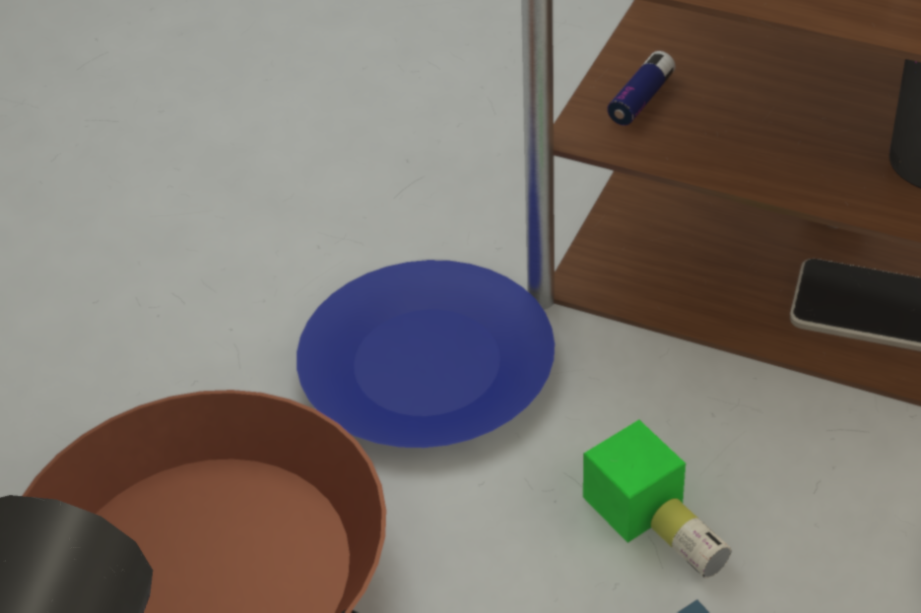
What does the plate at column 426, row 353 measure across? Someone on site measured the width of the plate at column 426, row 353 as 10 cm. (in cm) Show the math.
Physical span ≈ 10.0 cm (given)
There's nothing to calculate: the width is 10.0 cm.
